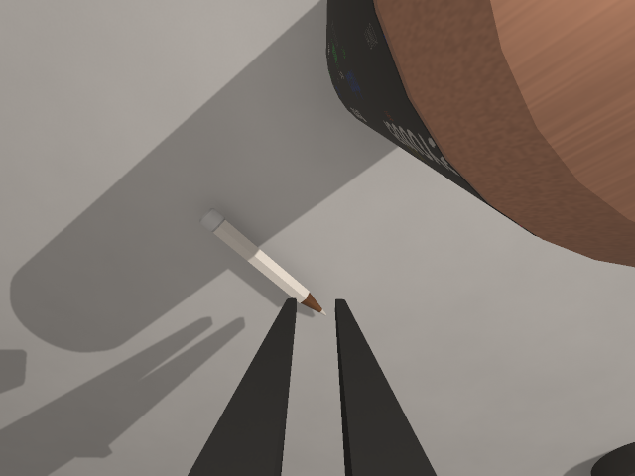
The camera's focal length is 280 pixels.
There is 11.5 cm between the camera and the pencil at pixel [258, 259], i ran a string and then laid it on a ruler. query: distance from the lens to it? 11.5 cm
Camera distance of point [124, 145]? around 10.3 cm
